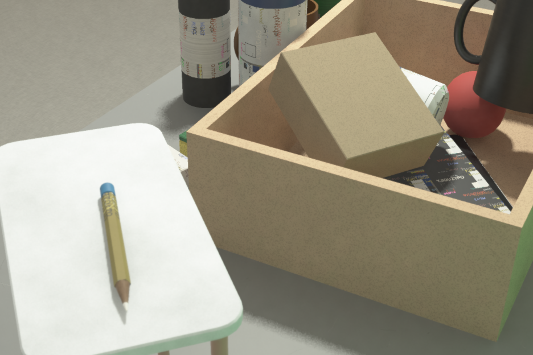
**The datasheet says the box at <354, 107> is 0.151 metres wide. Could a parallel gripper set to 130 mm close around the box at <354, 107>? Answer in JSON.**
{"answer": false}

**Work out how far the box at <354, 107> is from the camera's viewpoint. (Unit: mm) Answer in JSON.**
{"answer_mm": 1010}

